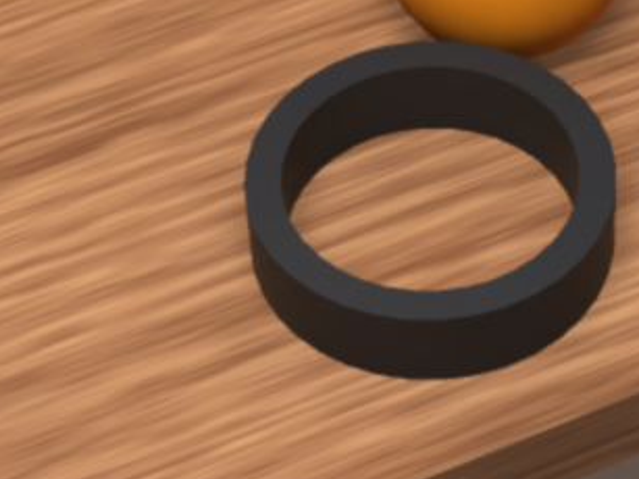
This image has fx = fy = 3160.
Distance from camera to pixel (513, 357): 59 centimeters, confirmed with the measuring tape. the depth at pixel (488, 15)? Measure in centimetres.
61.6 centimeters.
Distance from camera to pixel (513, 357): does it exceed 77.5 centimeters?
No.
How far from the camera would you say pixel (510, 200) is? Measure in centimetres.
61.8 centimeters.
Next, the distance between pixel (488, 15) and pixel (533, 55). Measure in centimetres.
1.8 centimeters.
